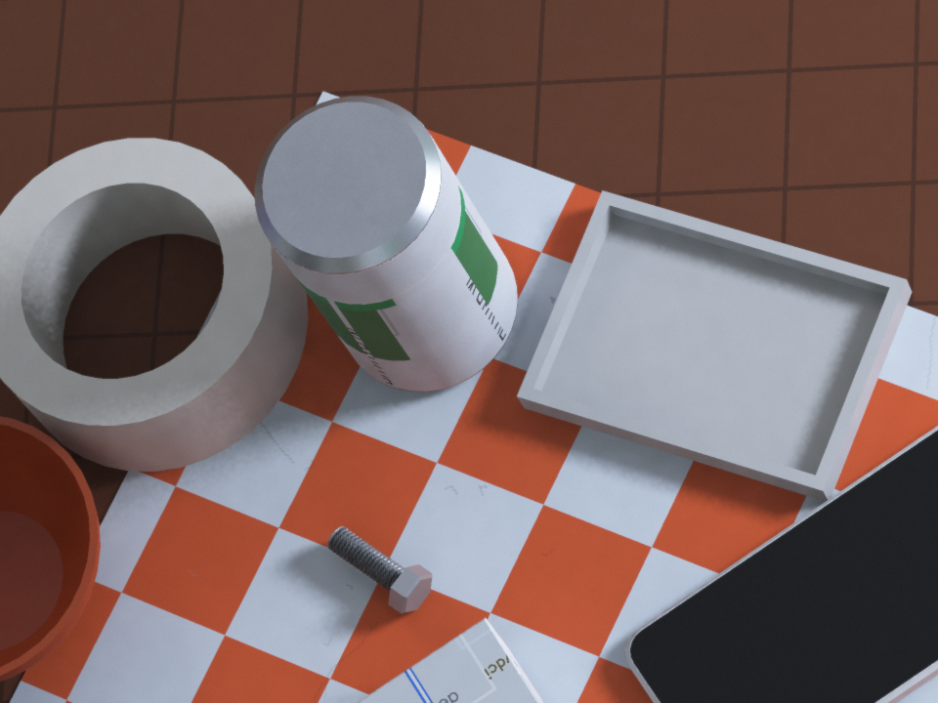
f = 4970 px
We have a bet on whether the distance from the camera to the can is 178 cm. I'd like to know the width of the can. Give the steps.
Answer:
Distance from the camera ≈ 171.8 cm
Edge pixels: (311, 298), (463, 190)
Size in pixels = √((463 - 311)² + (298 - 190)²) = 186 px
Real size = distance from the camera · size in pixels / focal length = 171.8 · 186 / 4970 = 6.4 cm
